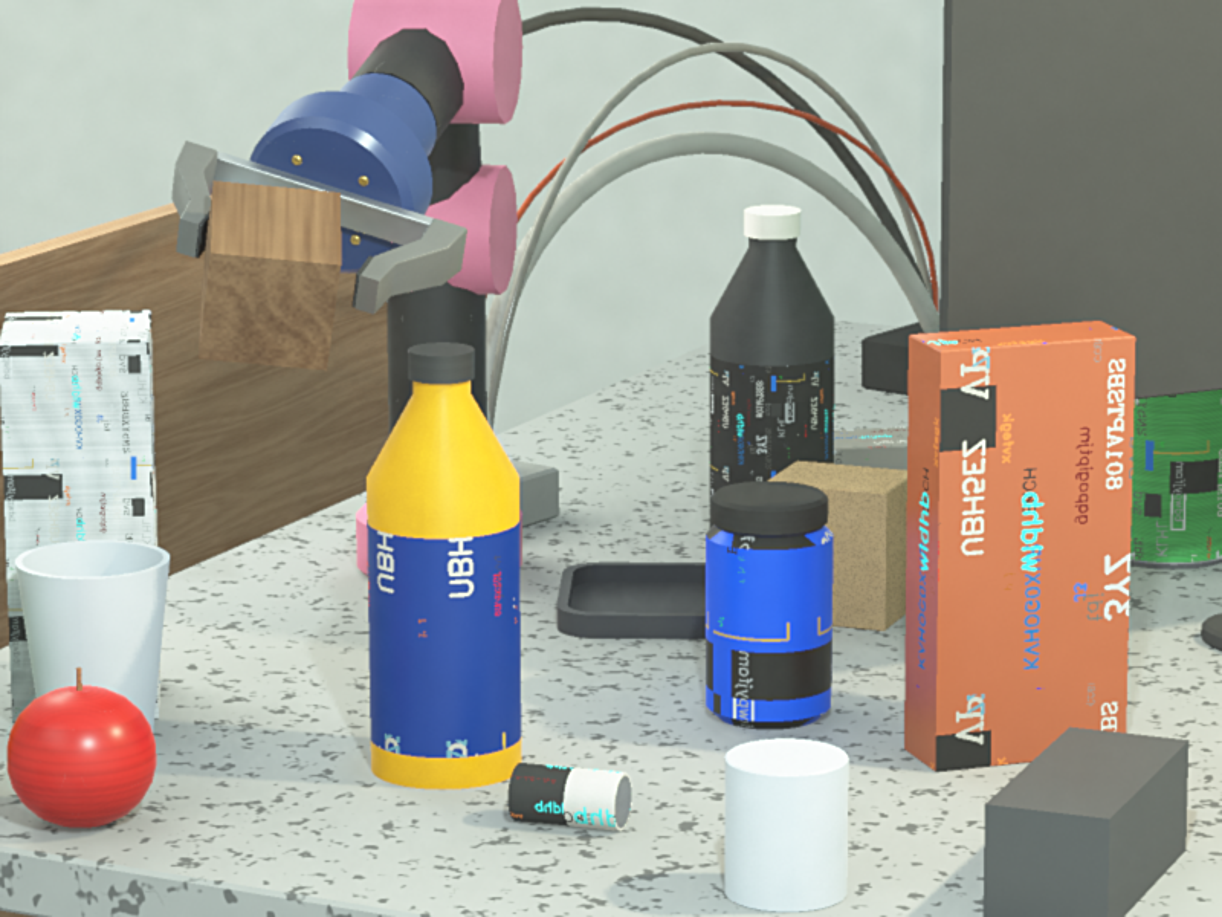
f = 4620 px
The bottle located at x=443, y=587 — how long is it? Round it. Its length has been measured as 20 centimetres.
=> It's 20 centimetres long.
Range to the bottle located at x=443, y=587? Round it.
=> The depth is 205 centimetres.
